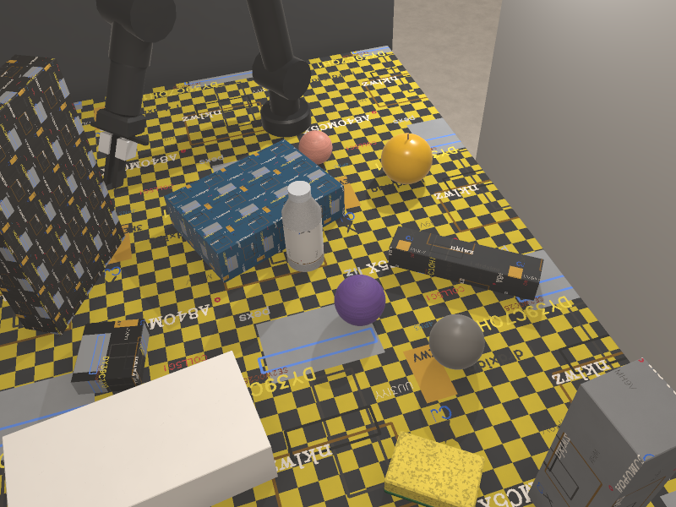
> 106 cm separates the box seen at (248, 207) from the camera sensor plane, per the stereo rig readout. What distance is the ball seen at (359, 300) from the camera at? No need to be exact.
91 cm
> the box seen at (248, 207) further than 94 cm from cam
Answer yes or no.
Yes
